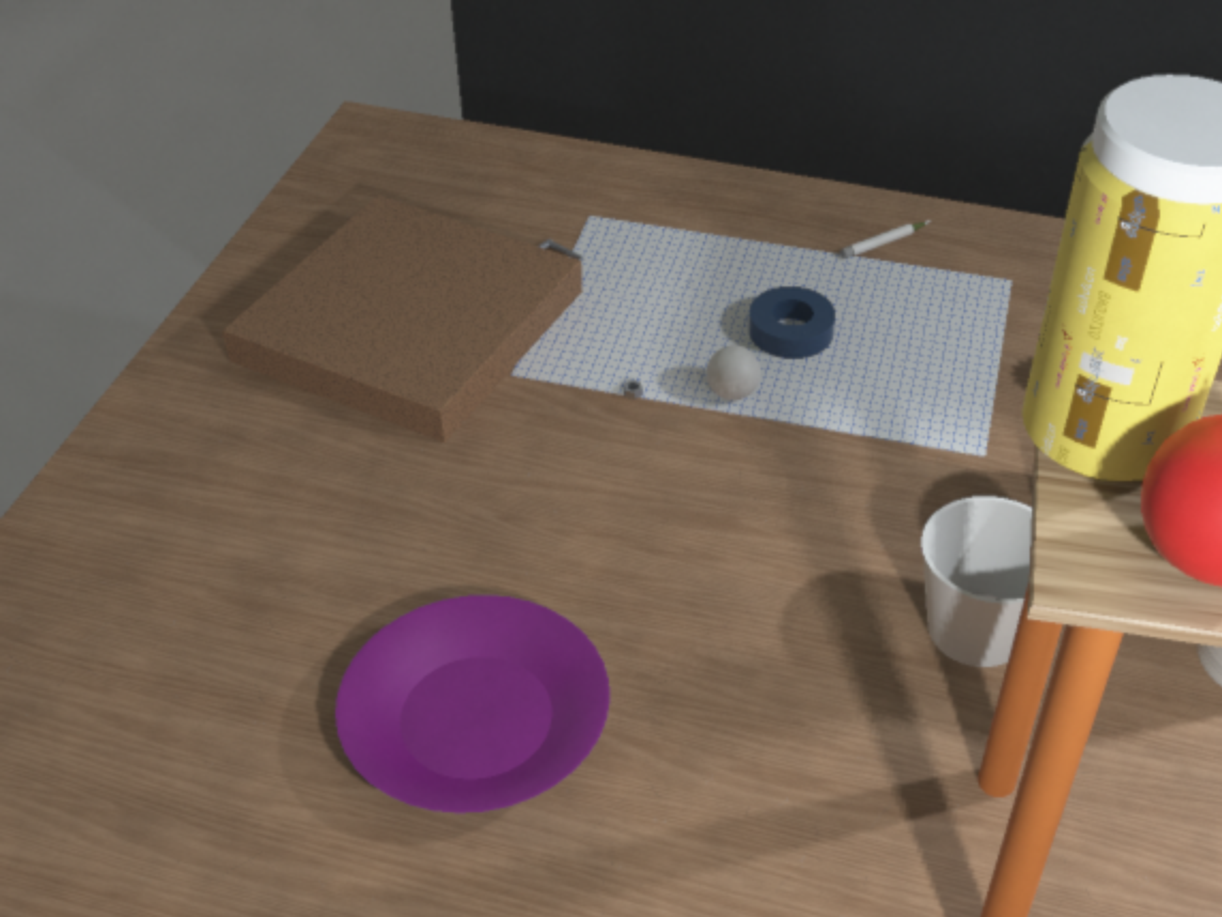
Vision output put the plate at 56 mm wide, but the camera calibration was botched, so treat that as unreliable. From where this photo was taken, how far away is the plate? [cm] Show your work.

Actual span ≈ 15.9 cm
Endpoints: (338, 703), (607, 703)
Span in the image = 607 - 338 = 269 px
Focal length ≈ 1540 px
Depth = focal length × actual span / span in the image = 1540 × 15.9 / 269 = 91.0 cm
